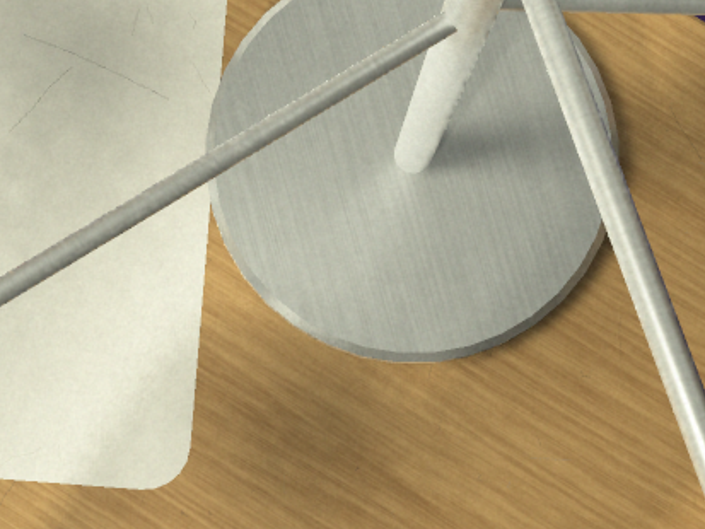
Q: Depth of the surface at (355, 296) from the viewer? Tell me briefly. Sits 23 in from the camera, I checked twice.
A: 23 in.
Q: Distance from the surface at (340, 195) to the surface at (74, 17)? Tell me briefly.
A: 4.1 in
